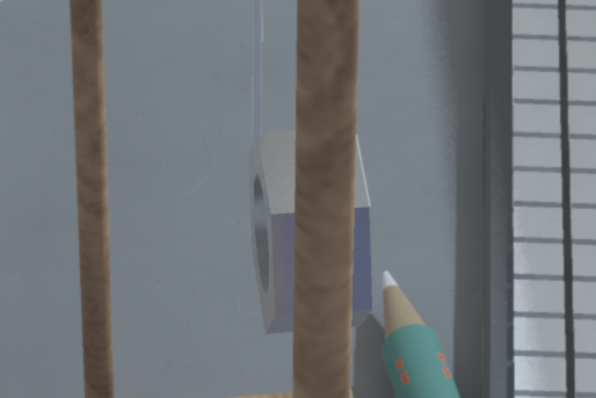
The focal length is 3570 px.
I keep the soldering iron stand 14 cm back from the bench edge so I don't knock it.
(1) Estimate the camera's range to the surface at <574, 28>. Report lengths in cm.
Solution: 125.6 cm
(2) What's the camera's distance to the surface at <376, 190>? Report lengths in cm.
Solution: 121 cm
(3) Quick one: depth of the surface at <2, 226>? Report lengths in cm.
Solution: 119.2 cm
